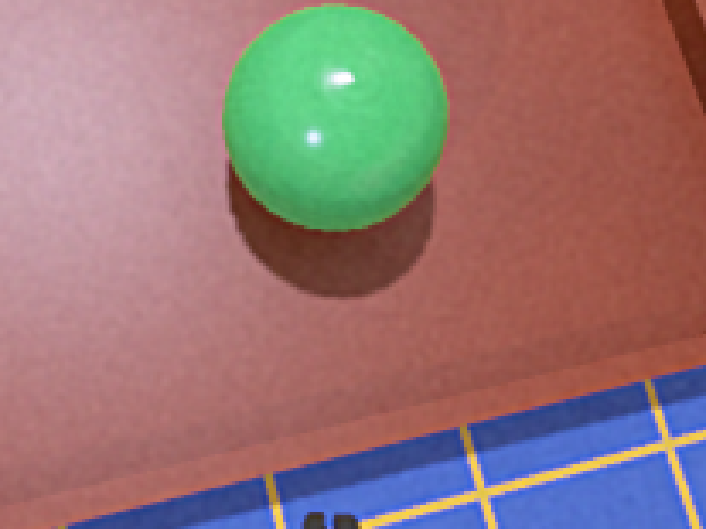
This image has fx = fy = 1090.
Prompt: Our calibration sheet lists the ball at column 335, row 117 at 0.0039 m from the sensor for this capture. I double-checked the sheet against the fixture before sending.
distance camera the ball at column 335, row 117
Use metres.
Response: 0.0039 m can't be right. It looks like about 0.186 m.

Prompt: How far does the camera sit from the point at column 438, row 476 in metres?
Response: 0.223 m.

